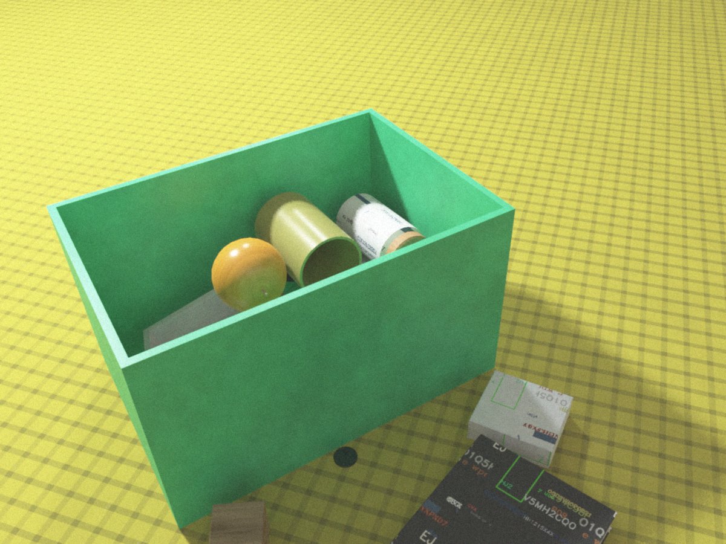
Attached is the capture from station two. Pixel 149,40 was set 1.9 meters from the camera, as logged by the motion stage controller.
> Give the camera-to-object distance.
1.9 meters
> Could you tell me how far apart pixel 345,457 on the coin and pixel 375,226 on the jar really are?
0.294 meters
